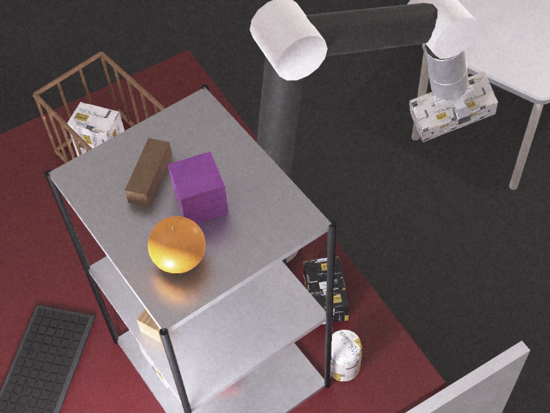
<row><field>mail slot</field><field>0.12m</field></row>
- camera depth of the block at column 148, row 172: 1.32m
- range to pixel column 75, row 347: 1.81m
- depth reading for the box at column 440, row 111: 1.84m
